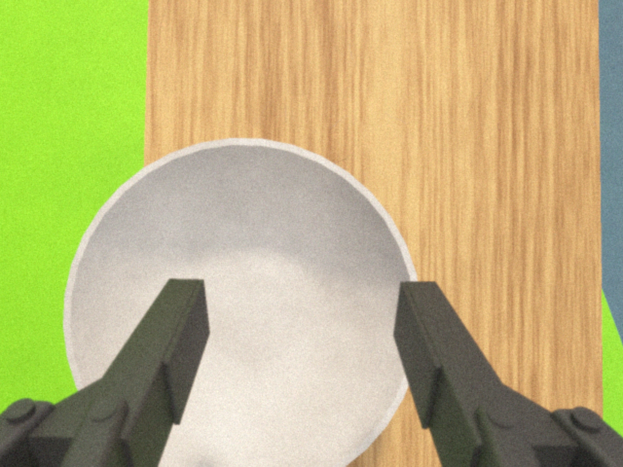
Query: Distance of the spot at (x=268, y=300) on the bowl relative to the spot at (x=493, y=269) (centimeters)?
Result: 12.2 centimeters
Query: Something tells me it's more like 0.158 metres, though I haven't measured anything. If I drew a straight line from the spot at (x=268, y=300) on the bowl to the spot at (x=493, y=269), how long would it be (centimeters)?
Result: 12.2 centimeters
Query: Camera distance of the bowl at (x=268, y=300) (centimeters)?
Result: 20.8 centimeters
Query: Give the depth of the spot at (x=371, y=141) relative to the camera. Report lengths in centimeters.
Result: 21.6 centimeters
